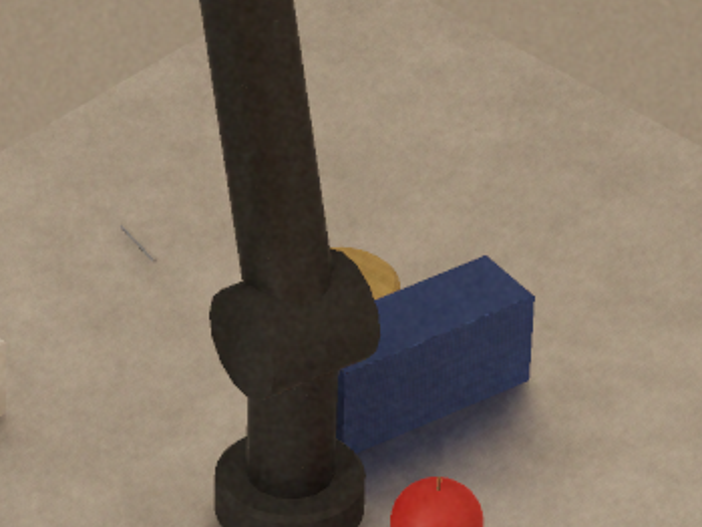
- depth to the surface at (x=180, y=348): 3.68 m.
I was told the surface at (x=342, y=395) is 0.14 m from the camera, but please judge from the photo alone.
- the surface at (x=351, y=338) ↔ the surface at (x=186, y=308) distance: 0.32 m.
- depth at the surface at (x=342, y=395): 3.56 m.
